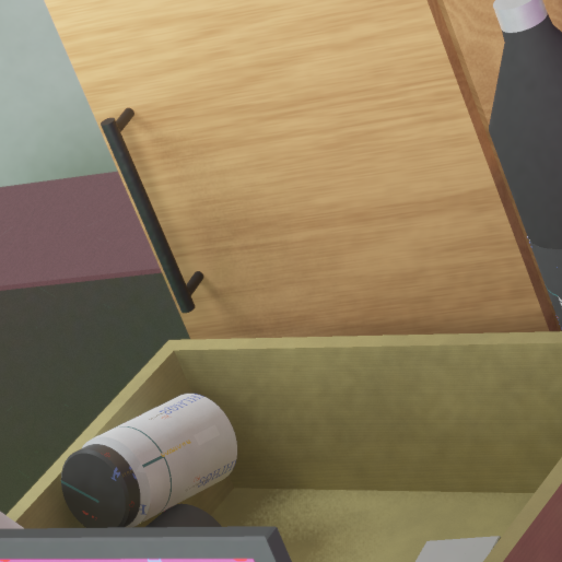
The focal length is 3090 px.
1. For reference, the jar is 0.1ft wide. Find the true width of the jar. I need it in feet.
0.1ft
